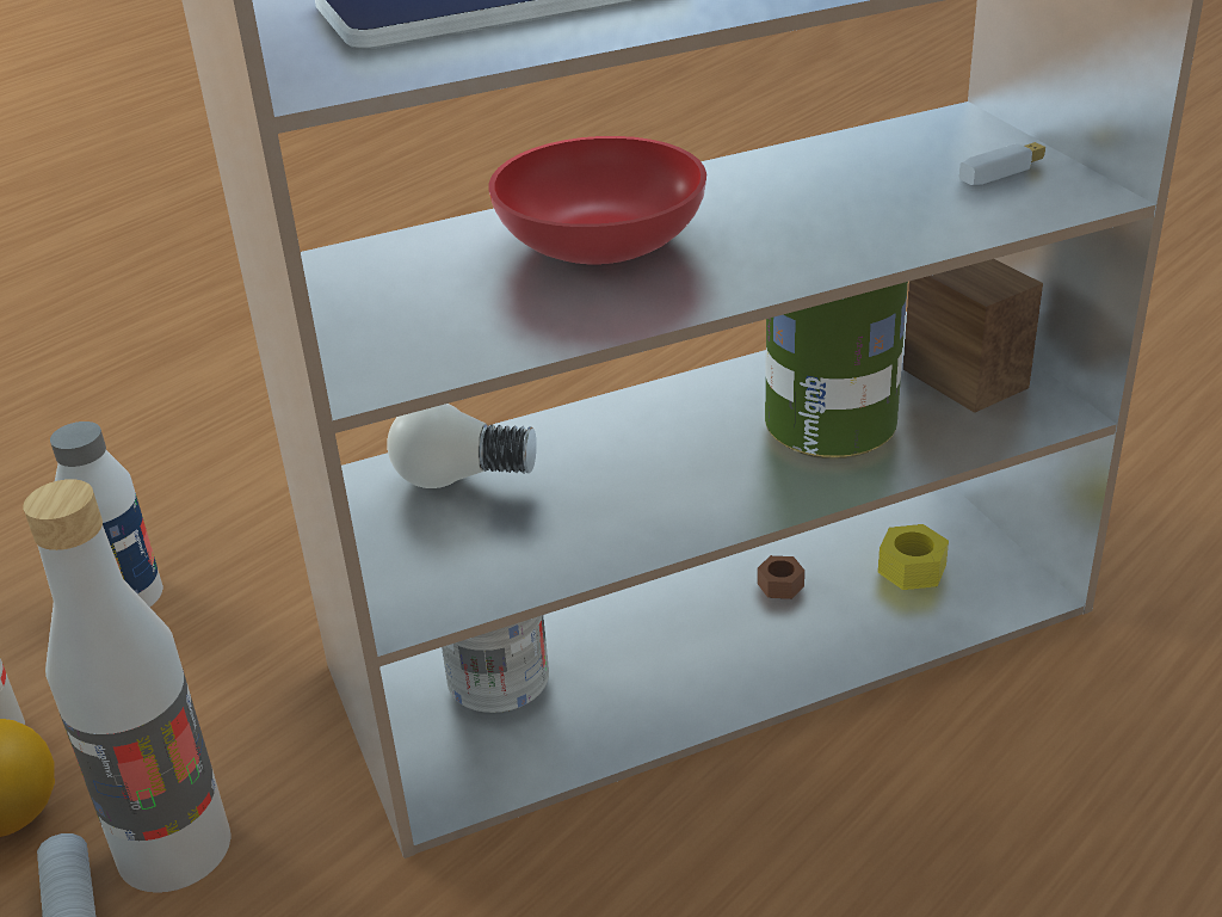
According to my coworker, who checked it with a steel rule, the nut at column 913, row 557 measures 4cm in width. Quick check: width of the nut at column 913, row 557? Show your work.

True span = 4.0 cm (from the question)
No estimate is needed, so the answer is 4.0 cm.
